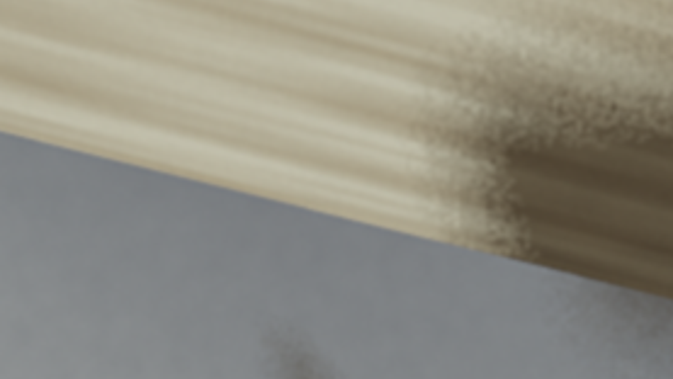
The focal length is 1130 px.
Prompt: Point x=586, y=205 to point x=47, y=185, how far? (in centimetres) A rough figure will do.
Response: 12

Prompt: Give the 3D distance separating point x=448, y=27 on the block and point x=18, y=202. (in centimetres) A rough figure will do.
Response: 13

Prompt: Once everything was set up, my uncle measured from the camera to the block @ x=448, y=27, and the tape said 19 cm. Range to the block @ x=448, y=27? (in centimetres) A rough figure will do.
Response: 19

